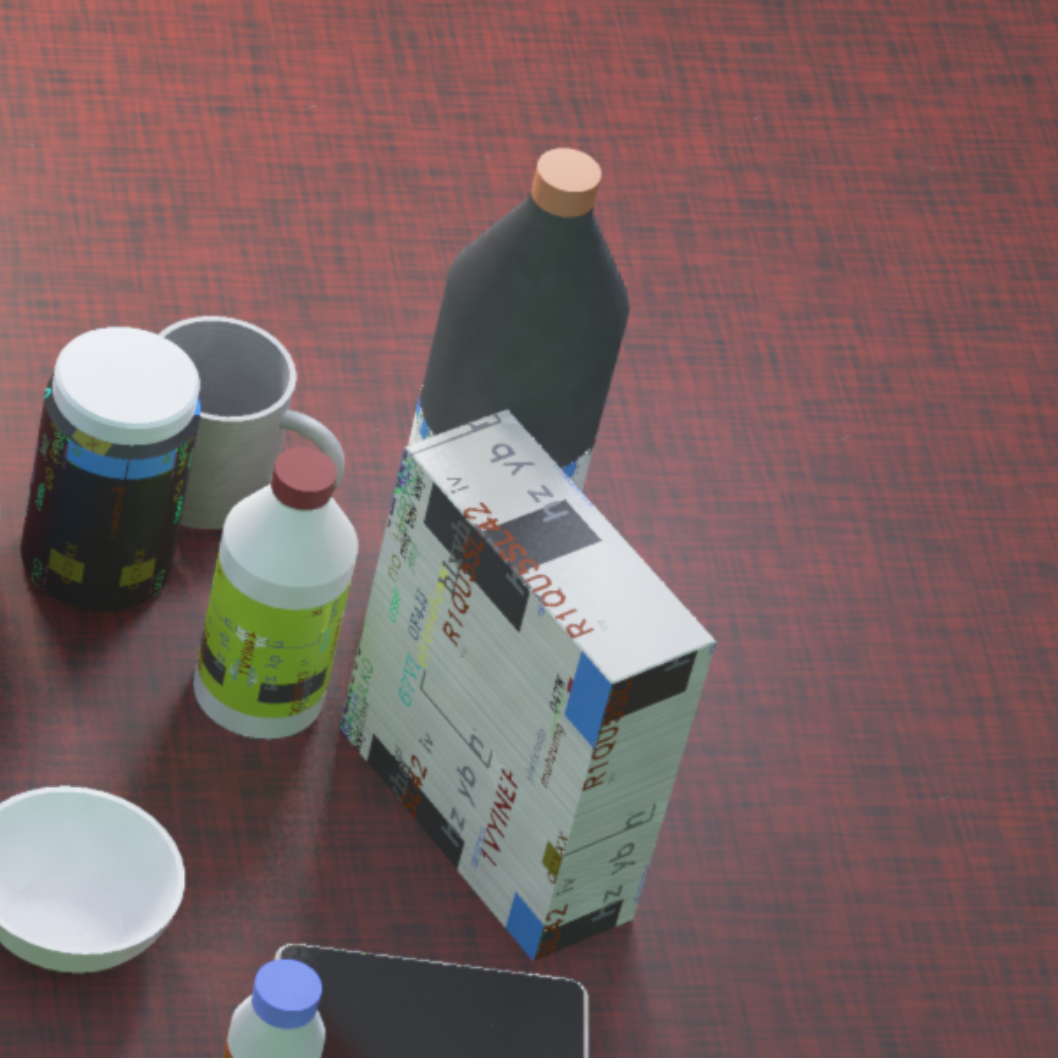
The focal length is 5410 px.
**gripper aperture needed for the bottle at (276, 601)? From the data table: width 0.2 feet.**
0.2 feet

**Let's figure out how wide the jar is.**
0.2 feet

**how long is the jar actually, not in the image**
0.5 feet

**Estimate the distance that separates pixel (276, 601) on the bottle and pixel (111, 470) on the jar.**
0.3 feet

